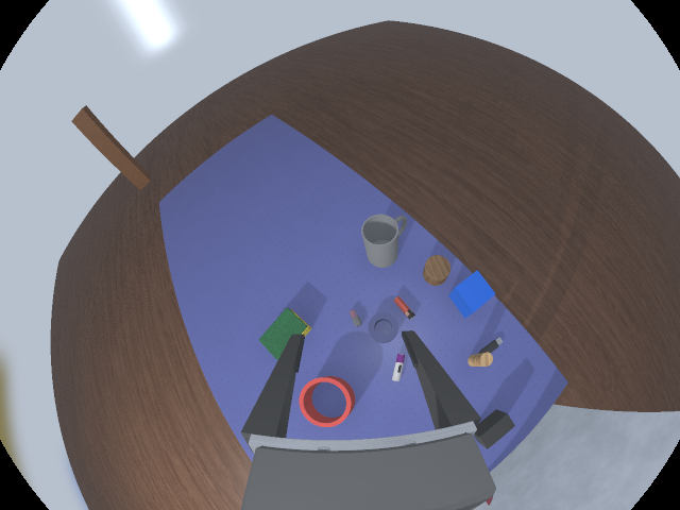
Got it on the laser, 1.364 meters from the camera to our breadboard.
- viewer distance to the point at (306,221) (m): 0.585
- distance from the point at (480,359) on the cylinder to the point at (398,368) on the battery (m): 0.145
